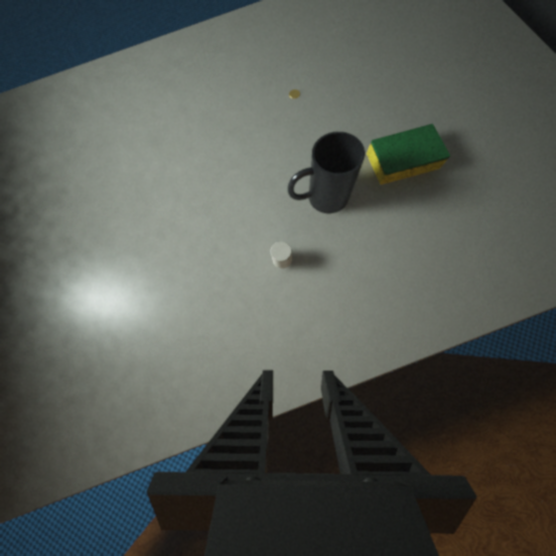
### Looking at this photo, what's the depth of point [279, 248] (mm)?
about 337 mm

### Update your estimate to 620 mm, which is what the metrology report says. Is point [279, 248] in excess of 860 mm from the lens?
no

